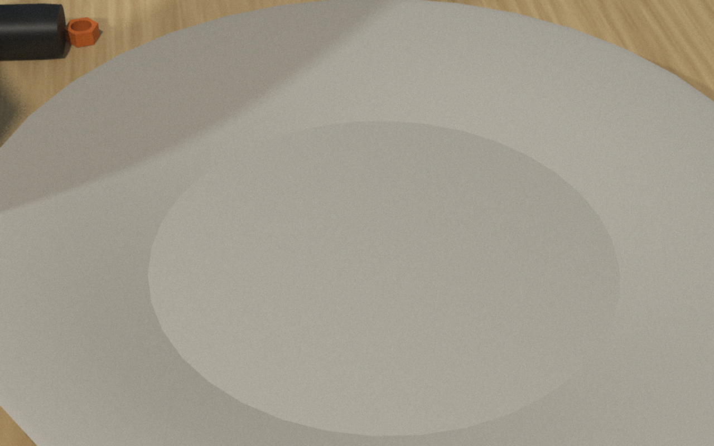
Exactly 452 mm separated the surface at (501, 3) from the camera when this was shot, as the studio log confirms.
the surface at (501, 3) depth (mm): 452
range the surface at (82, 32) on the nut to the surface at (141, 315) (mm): 136
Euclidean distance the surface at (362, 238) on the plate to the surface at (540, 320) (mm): 53
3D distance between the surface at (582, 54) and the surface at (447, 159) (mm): 56
